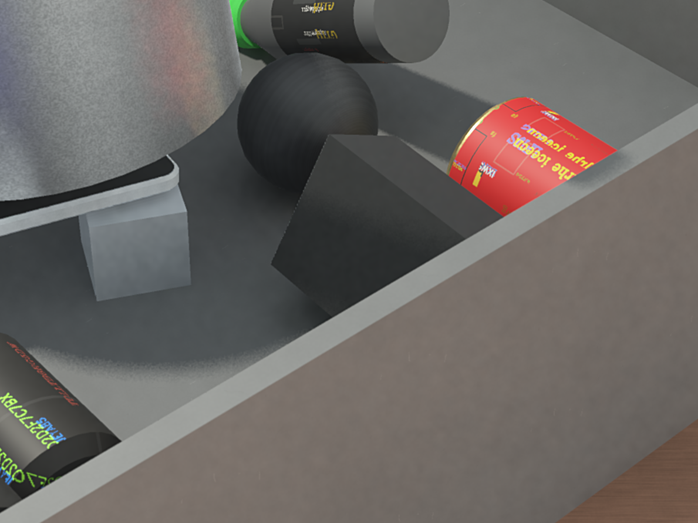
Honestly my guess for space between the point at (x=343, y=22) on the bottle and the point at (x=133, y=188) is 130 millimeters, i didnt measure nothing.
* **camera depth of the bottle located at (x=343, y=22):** 793 millimeters.
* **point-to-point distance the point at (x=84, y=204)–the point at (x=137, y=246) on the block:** 33 millimeters.
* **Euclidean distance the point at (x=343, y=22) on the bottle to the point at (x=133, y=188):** 139 millimeters.
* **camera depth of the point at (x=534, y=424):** 604 millimeters.
